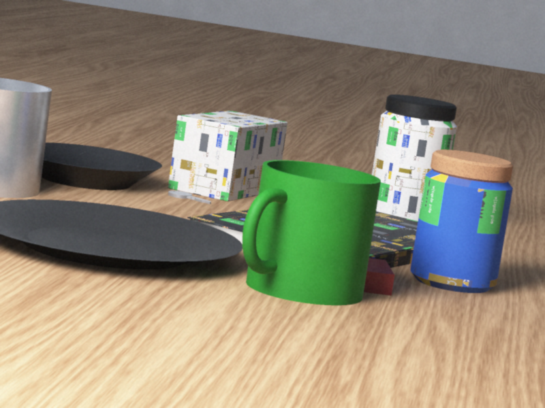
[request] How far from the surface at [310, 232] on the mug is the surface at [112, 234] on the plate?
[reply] 0.7 ft
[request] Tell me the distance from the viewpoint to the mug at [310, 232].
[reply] 4 ft
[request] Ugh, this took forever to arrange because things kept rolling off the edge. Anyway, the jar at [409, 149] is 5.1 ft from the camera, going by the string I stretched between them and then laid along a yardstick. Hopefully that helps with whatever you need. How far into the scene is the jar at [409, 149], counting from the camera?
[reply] 5.1 ft
